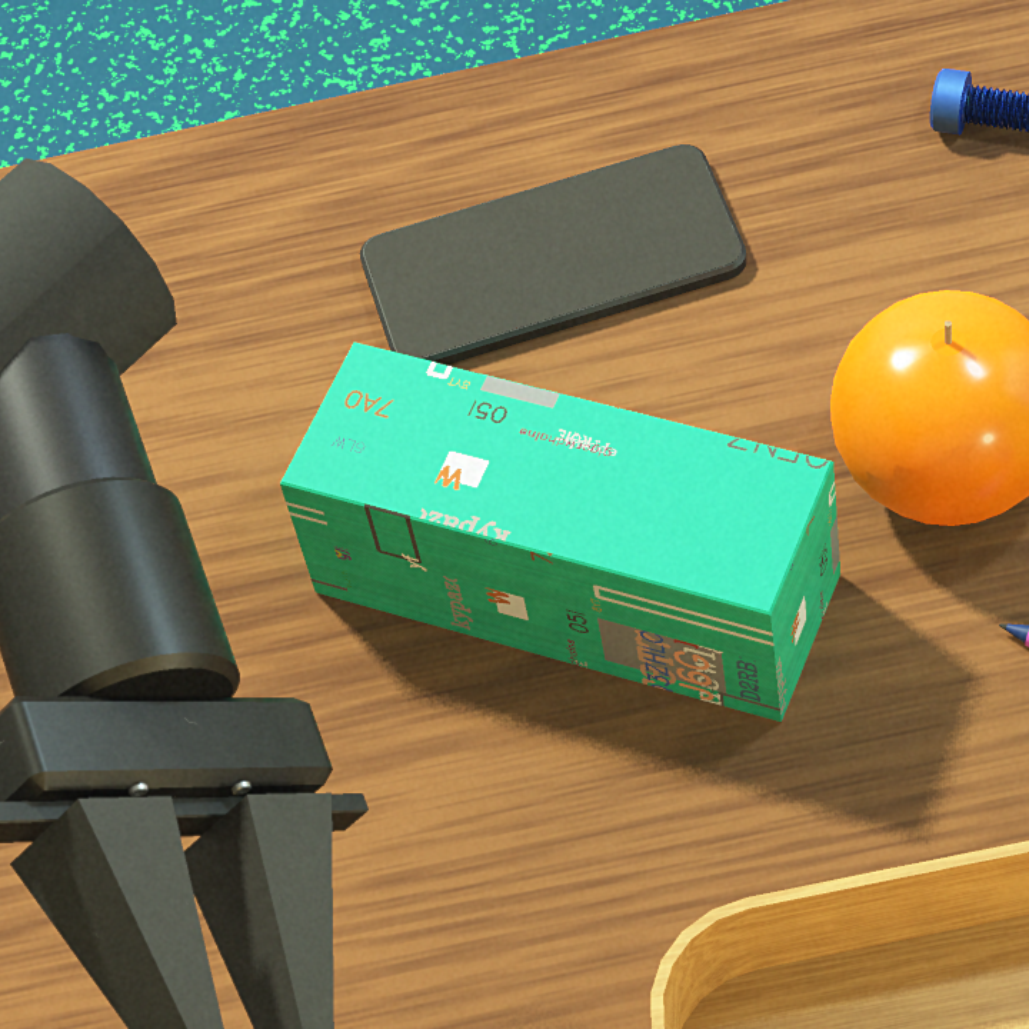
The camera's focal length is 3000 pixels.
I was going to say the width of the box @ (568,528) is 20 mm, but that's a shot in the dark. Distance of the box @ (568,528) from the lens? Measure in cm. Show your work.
Physical size ~ 9.3 cm
Edges: (526, 651), (595, 401)
Size in the image = sqrt((595 - 526)**2 + (651 - 401)**2) = 259 px
Distance from the camera = focal length * physical size / size in the image = 3000 * 9.3 / 259 = 107.7 cm
